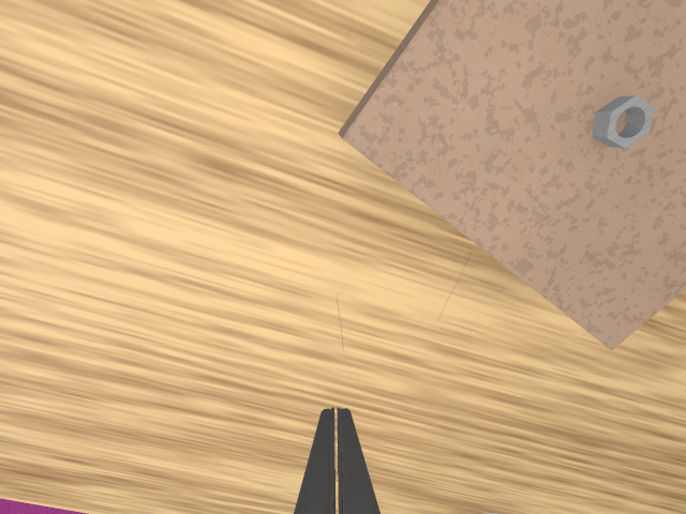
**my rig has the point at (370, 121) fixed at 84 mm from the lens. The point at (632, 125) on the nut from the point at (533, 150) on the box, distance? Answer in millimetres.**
23

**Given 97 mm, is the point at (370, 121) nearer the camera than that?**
yes

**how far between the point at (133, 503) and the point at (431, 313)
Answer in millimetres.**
203

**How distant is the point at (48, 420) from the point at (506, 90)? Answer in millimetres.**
242

